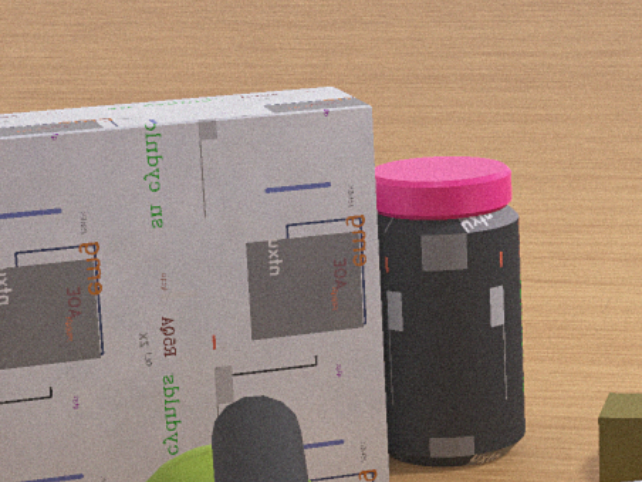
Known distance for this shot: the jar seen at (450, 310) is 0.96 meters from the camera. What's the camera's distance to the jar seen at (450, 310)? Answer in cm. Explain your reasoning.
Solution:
Depth = 96.0 cm, as given
So the depth is 96.0 cm.
